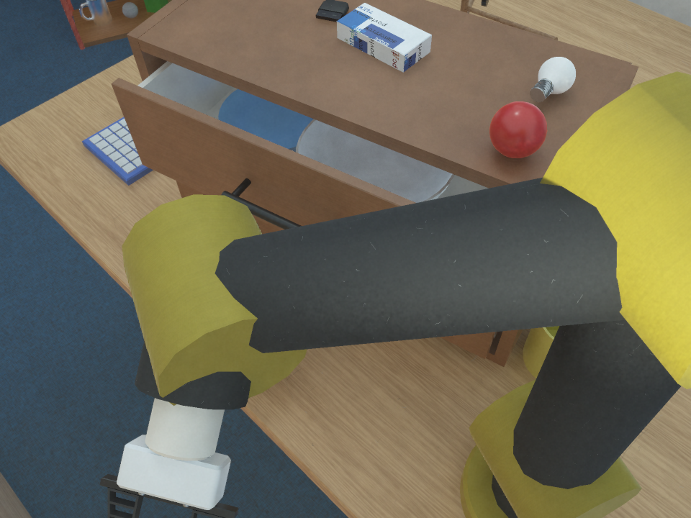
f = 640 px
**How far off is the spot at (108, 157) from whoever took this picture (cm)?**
Roughly 102.3 cm

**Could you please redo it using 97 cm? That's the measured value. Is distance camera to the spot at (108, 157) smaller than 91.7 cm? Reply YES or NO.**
NO

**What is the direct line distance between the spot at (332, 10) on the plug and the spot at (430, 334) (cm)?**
Roughly 45.8 cm

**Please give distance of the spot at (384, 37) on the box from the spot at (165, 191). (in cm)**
Roughly 44.7 cm

